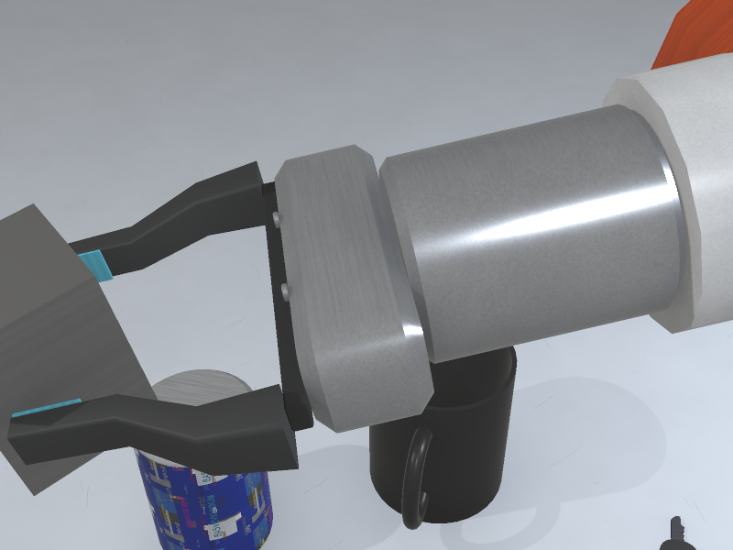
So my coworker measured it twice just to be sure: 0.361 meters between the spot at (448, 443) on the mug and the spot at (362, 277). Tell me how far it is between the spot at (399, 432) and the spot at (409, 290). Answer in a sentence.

Taking depth into account, the spot at (399, 432) and the spot at (409, 290) are 0.361 meters apart.

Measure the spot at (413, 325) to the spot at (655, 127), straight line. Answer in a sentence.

Going straight from the spot at (413, 325) to the spot at (655, 127) covers 0.105 meters.

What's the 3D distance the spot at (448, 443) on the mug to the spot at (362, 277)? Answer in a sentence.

As the crow flies, the spot at (448, 443) on the mug to the spot at (362, 277) is 0.361 meters.

